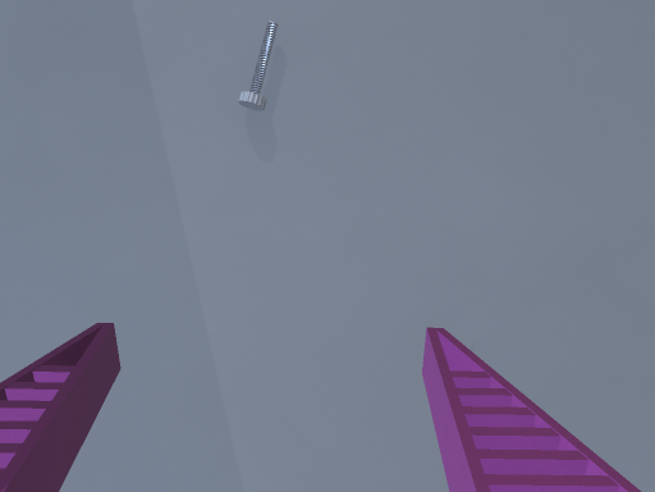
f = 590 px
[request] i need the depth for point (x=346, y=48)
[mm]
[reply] 159
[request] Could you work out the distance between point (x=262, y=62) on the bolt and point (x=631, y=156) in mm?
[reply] 101
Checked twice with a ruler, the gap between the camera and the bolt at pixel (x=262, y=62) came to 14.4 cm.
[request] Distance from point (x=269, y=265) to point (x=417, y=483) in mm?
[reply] 64
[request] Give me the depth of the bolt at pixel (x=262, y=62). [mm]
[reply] 144
